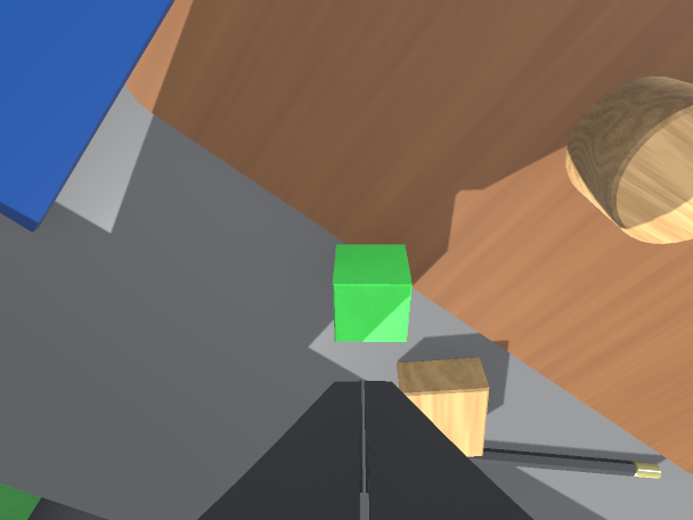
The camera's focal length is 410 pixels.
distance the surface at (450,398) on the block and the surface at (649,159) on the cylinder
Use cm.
11.1
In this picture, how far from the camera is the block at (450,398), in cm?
16.7
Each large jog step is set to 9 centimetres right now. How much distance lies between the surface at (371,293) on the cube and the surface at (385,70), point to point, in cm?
6.5
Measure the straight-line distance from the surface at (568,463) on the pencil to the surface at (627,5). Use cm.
20.7
